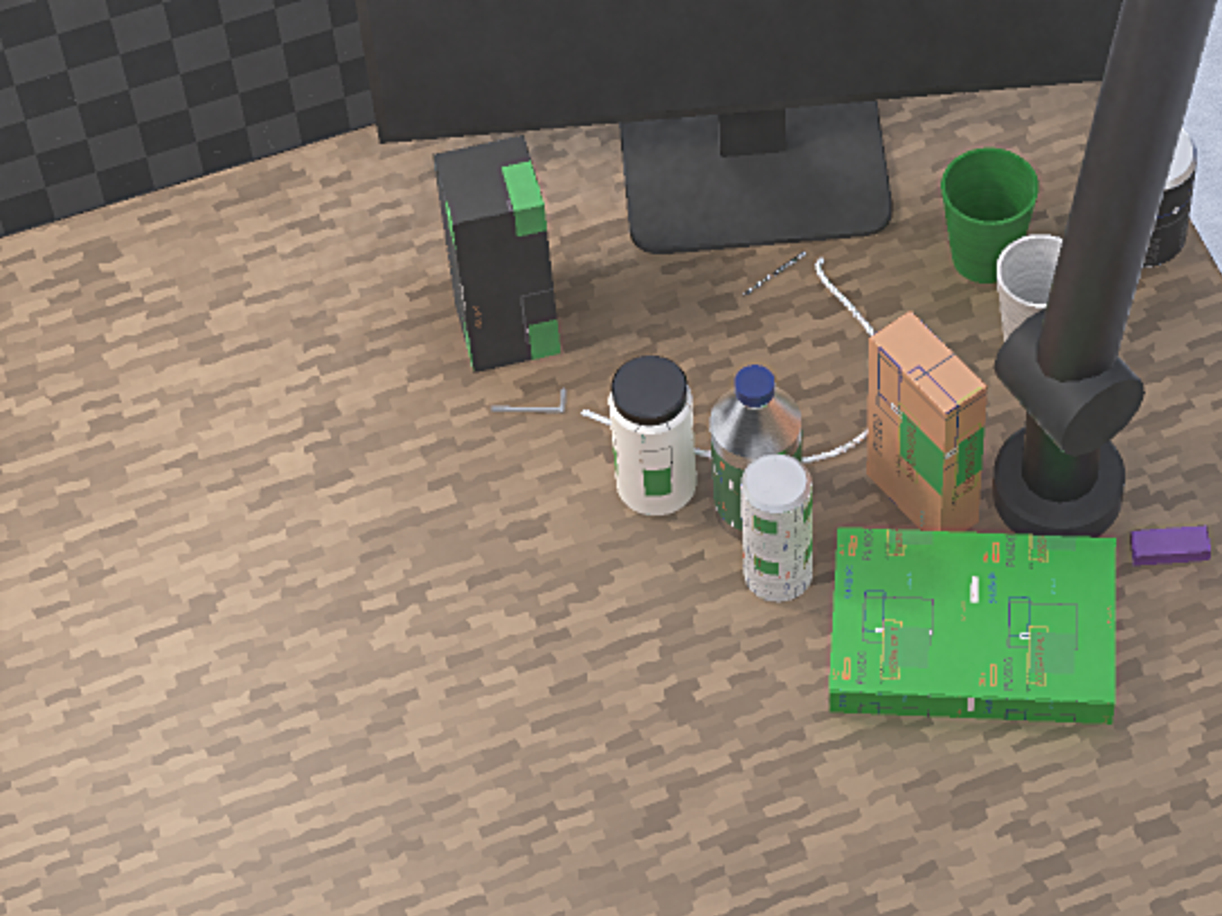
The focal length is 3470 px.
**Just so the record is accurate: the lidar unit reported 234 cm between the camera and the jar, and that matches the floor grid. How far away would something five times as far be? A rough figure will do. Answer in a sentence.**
Going by the figure you gave, it's 1170 cm.

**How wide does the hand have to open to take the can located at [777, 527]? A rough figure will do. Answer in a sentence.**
The width across the can located at [777, 527] works out to 5 cm.

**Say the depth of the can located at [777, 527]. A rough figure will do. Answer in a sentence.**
The can located at [777, 527] is at a depth of 230 cm.

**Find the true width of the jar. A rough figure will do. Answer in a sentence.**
In reality, the jar is 5 cm wide.

